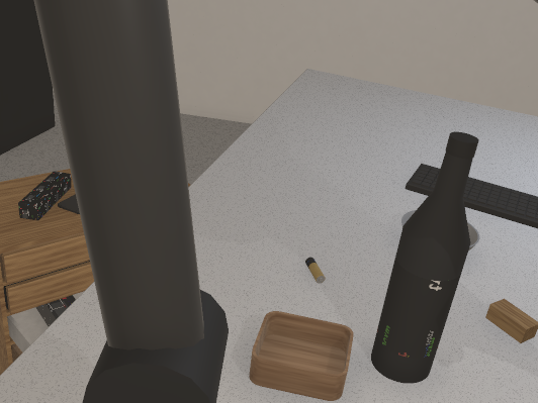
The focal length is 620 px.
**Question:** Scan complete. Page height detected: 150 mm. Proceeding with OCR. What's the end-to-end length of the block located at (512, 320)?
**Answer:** 73 mm.

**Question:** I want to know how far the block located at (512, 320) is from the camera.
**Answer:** 852 mm.

